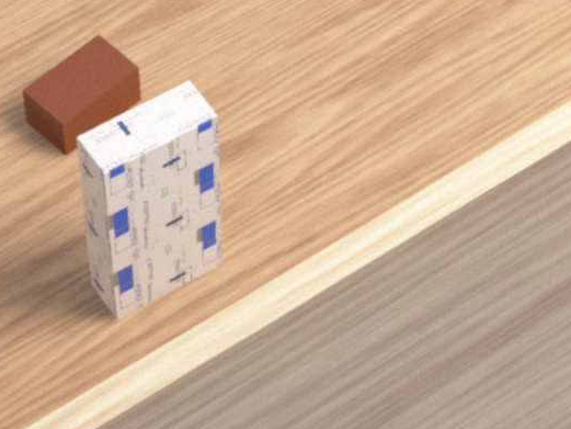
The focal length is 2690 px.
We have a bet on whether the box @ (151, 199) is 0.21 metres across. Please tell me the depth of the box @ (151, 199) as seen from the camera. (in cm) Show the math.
Physical size ~ 10.0 cm
Endpoints: (83, 207), (220, 193)
Size in the image = sqrt((220 - 83)**2 + (207 - 193)**2) = 138 px
Distance from the camera = focal length * physical size / size in the image = 2690 * 10.0 / 138 = 194.9 cm
